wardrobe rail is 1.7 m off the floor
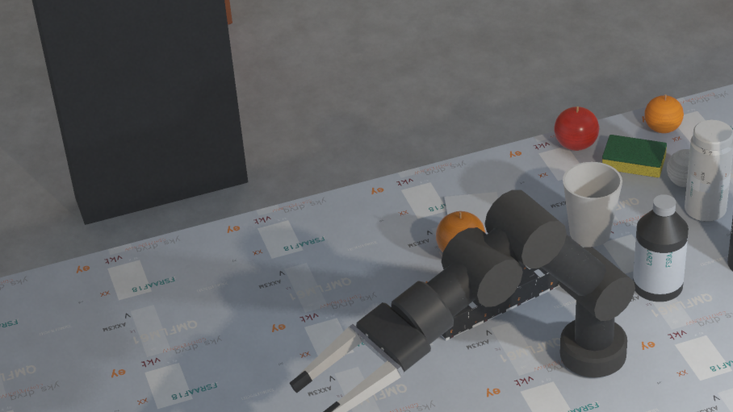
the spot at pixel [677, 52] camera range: 4.1 m.
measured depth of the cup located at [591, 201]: 2.3 m.
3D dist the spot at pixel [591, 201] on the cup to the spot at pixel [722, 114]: 0.4 m.
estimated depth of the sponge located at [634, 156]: 2.5 m.
